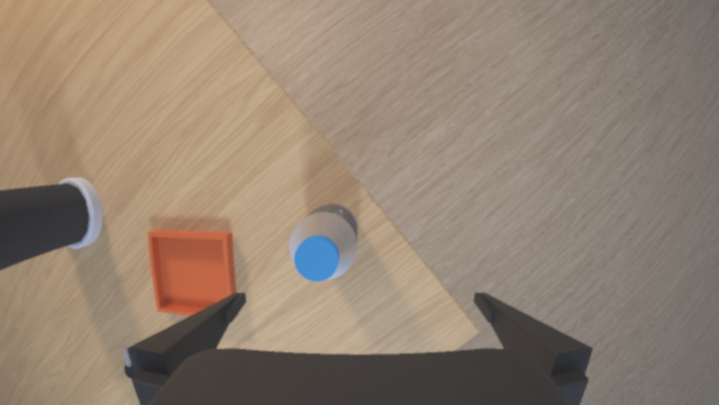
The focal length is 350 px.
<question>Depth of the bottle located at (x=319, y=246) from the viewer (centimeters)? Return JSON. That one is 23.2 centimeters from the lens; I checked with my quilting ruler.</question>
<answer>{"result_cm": 23.2}</answer>
